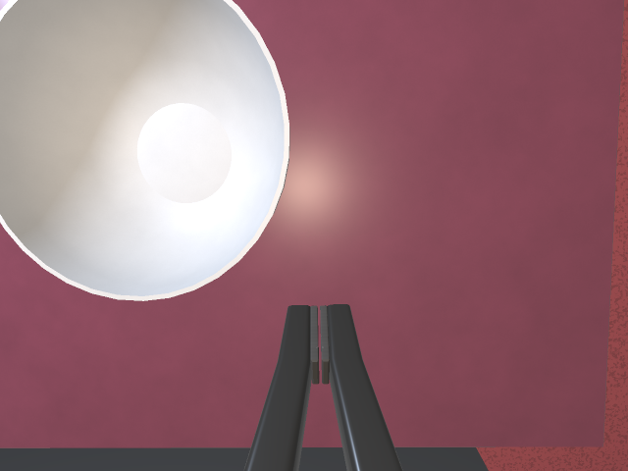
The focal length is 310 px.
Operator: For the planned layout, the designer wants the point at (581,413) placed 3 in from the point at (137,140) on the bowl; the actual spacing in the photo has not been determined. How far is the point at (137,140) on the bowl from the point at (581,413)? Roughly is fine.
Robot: 17 in.
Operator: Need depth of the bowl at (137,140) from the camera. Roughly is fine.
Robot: 10 in.
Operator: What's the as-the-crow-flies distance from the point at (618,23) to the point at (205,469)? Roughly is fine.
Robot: 31 in.
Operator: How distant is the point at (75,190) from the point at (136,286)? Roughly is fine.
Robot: 4 in.
